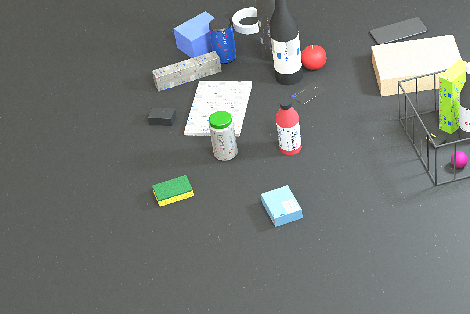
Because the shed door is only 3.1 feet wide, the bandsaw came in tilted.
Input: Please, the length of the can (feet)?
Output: 0.4 feet
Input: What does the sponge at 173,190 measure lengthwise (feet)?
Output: 0.3 feet
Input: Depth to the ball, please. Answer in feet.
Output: 9.8 feet
